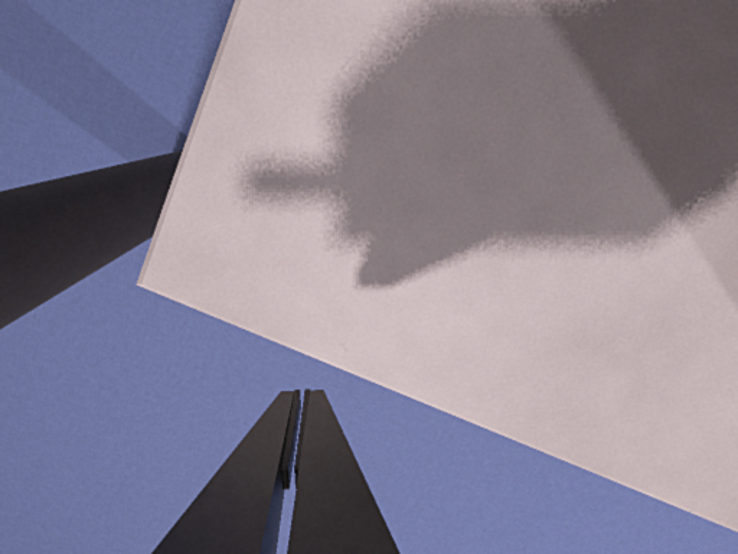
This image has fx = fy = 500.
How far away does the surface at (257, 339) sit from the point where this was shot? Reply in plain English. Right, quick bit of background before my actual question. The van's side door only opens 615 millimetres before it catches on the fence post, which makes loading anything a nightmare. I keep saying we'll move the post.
That's 907 millimetres.
